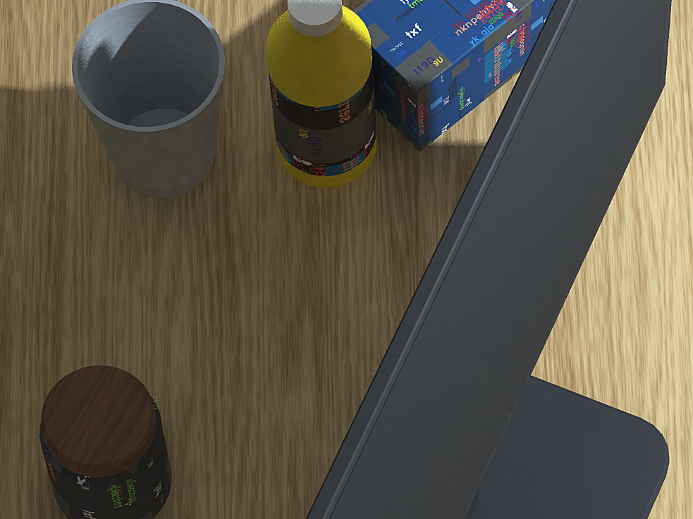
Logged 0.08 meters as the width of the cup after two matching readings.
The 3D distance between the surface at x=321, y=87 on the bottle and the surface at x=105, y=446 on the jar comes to 0.23 meters.
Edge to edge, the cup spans 0.08 meters.
